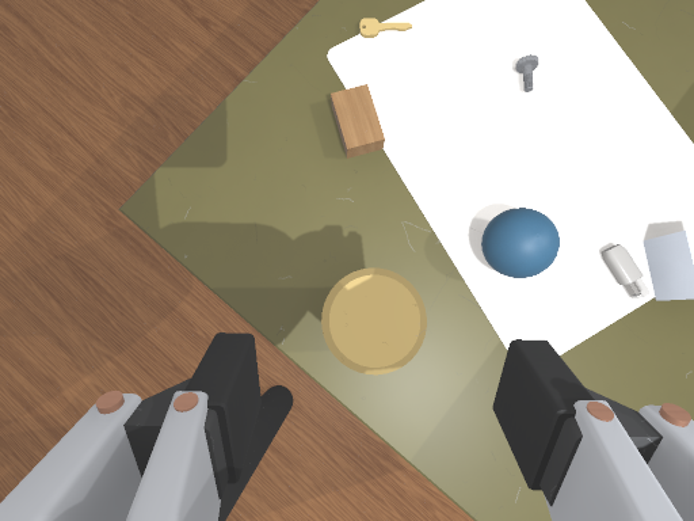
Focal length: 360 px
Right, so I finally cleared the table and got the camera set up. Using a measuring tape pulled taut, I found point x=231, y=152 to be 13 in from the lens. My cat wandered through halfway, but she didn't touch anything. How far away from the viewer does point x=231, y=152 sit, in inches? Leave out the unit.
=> 13
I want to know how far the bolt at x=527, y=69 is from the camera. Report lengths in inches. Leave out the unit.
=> 12.9
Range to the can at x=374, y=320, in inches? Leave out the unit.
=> 6.9
